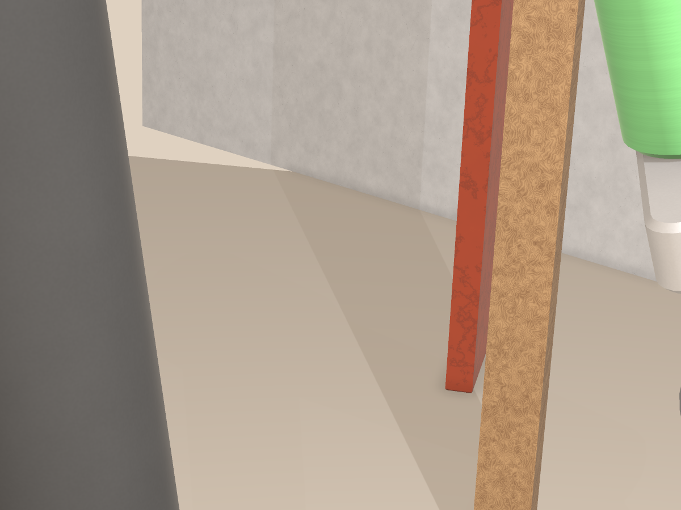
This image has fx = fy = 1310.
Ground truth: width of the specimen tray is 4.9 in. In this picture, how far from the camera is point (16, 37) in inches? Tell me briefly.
Approximately 10.4 in.
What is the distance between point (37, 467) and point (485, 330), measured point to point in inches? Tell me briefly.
approx 116.2 in
